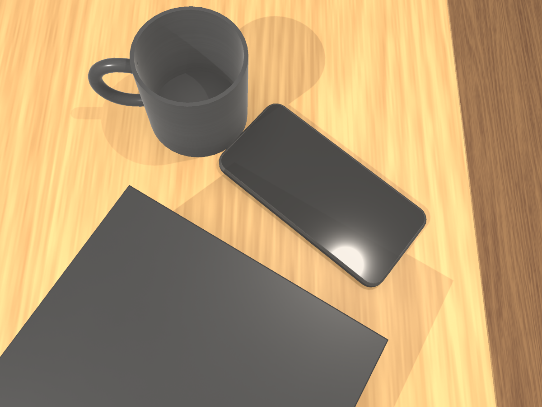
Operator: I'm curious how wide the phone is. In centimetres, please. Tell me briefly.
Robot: For the phone, the width is 7.7 cm.
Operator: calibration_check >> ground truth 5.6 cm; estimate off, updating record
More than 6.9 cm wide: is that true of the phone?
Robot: No
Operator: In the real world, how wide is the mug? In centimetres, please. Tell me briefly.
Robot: The mug has a width of 7.6 cm.
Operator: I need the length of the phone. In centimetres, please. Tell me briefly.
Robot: The true length of the phone, not its pixel size, is 11.5 cm.
